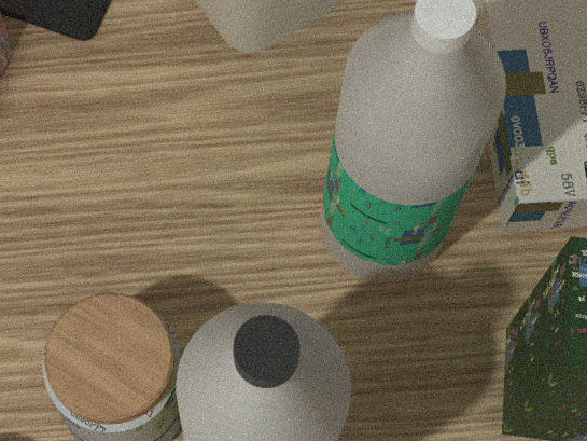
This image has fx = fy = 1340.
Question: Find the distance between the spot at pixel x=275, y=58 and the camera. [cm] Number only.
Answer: 100.3

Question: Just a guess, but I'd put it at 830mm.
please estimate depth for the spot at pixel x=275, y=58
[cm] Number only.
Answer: 100.3

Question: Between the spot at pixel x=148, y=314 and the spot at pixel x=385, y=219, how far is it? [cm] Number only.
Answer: 15.6

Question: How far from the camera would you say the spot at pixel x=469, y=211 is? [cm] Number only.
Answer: 96.8

